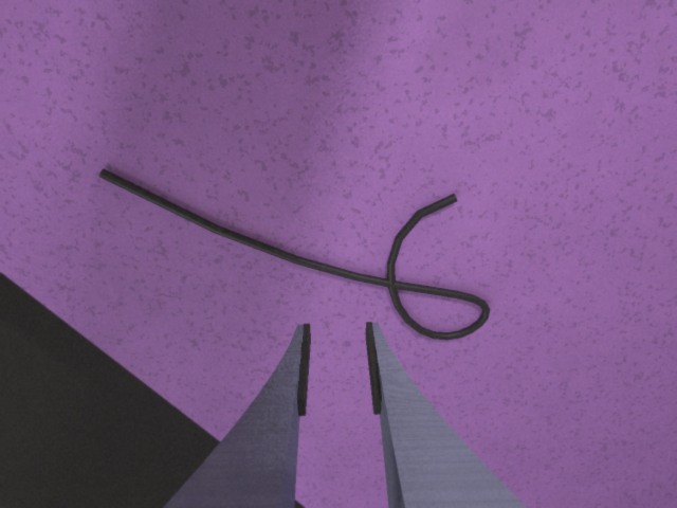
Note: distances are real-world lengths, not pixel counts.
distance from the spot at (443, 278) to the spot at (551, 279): 7 cm.
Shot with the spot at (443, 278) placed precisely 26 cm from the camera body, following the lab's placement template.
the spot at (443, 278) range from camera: 26 cm.
